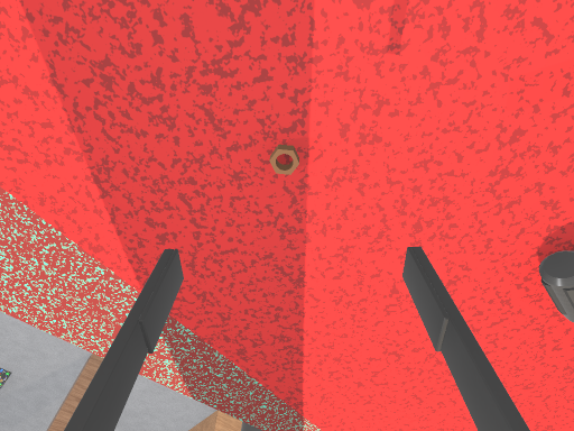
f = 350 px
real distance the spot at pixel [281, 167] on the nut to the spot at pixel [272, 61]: 4.9 cm
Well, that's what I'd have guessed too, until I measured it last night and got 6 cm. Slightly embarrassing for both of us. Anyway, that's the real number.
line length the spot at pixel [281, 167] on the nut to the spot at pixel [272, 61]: 6 cm
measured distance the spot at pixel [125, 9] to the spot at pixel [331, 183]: 14.6 cm
